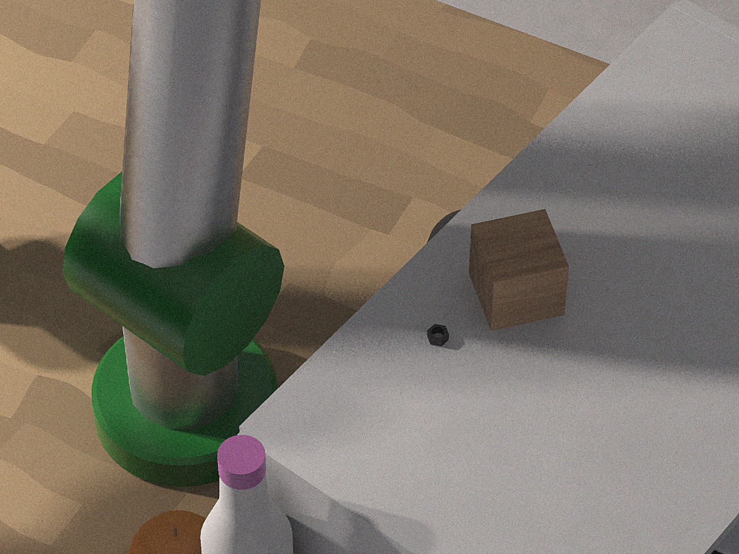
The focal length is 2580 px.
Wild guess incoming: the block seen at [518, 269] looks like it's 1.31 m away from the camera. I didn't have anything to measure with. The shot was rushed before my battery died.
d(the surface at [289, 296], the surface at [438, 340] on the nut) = 0.29 m
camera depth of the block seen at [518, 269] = 1.69 m
